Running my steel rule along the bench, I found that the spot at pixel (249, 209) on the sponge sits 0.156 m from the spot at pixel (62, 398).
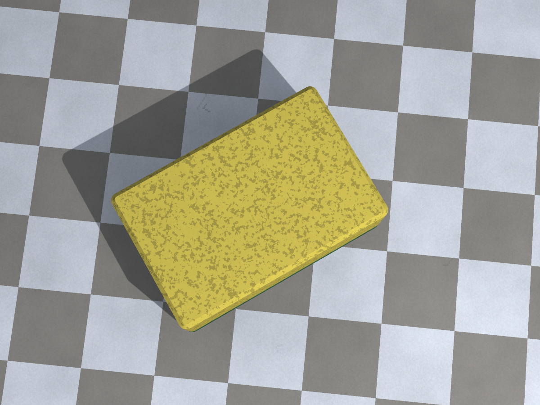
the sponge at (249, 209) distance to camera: 0.496 m
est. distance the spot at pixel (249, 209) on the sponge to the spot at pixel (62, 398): 0.156 m
